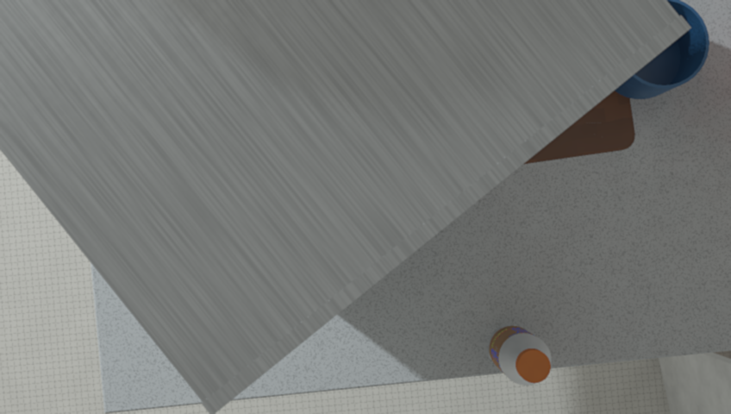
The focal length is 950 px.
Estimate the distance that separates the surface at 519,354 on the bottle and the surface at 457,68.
Approximately 56.4 cm.
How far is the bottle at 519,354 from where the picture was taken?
Estimated at 87.4 cm.
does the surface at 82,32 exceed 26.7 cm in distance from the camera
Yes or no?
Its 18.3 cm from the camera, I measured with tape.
No
